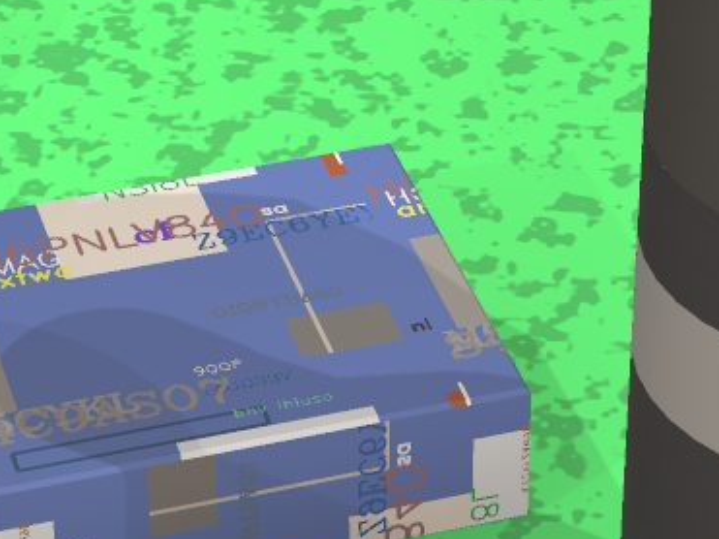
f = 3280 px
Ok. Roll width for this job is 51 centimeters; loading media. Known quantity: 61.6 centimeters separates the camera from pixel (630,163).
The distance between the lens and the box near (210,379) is 51.9 centimeters.
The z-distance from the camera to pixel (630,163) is 61.6 centimeters.
